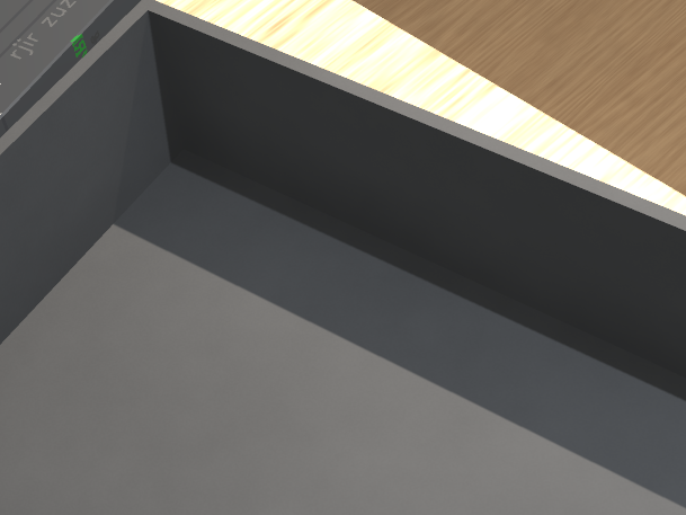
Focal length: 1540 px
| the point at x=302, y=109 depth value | 52.9 cm. |
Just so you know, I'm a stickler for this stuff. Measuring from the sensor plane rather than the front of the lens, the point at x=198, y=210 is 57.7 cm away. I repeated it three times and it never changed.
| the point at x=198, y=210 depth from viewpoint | 57.7 cm. |
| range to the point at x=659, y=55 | 150.1 cm. |
